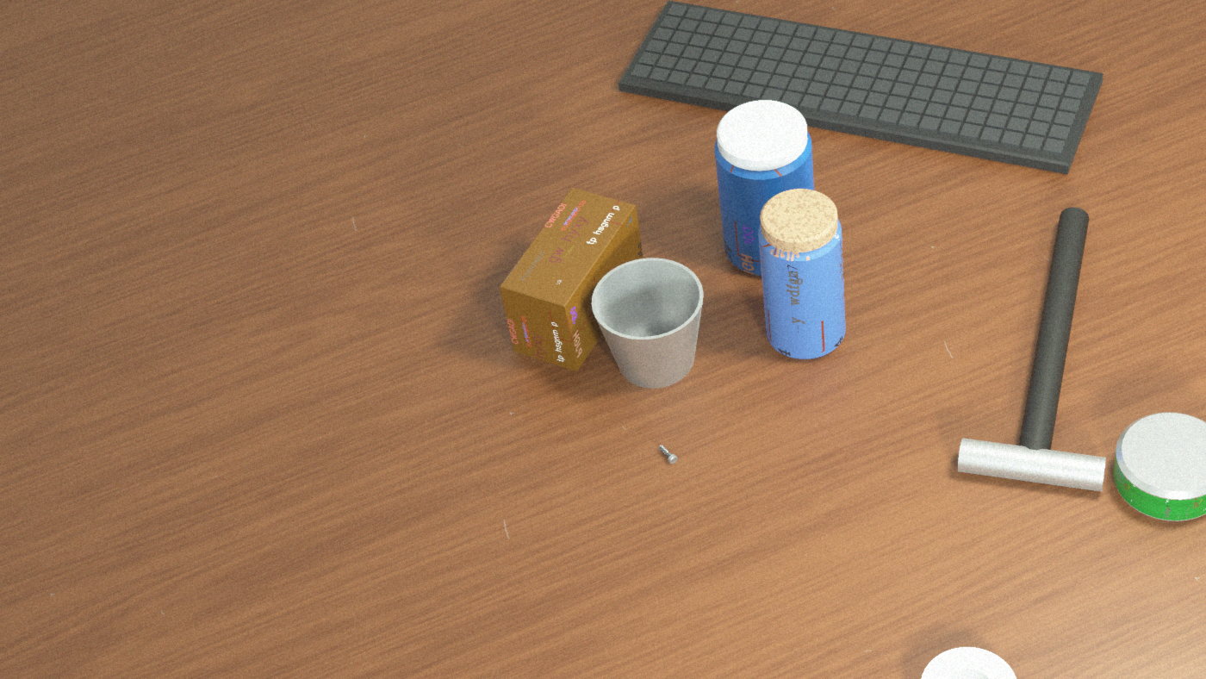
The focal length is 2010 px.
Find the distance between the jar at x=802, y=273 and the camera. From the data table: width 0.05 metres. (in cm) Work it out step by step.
Physical size = 5.0 cm, as given
Edge pixels: (761, 276), (842, 271)
Size in the image = √((842 - 761)² + (276 - 271)²) = 81 px
Distance from the camera = focal length × physical size / size in the image = 2010 × 5.0 / 81 = 124.1 cm
